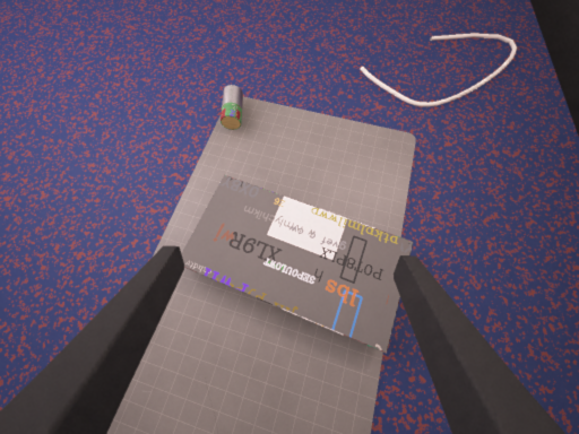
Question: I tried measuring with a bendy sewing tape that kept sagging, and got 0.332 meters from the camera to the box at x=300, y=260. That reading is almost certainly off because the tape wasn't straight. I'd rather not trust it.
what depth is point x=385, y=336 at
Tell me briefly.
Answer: Somewhere near 0.219 meters.

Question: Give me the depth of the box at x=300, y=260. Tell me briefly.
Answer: About 0.243 meters.

